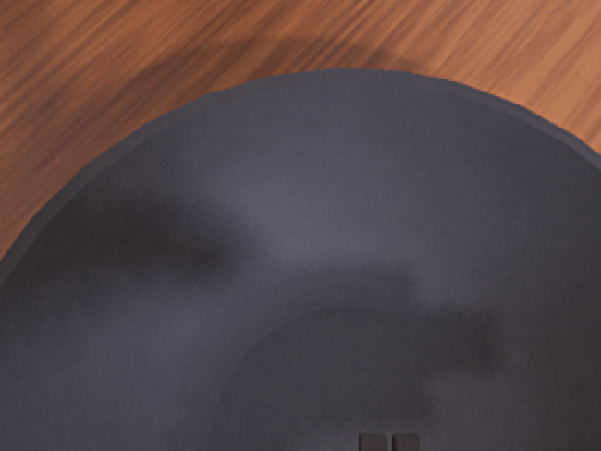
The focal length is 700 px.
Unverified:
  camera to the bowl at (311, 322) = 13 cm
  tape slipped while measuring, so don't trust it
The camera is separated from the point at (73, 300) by 15 cm.
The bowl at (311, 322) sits 18 cm from the camera.
